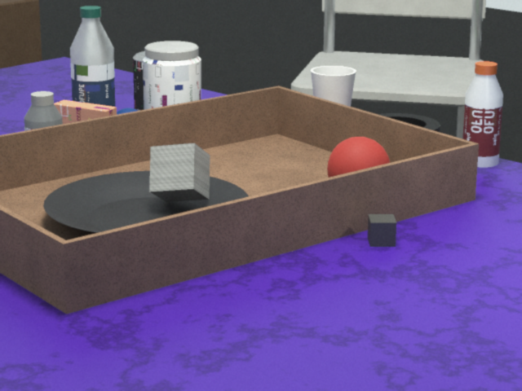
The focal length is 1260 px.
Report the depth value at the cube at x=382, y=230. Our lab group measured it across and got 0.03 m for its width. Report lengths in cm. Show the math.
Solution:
Real size ≈ 3.0 cm (from the question)
Endpoints: (368, 230), (395, 230)
Size in the image = 395 - 368 = 27 px
Depth = focal length × real size / size in the image = 1260 × 3.0 / 27 = 140.0 cm
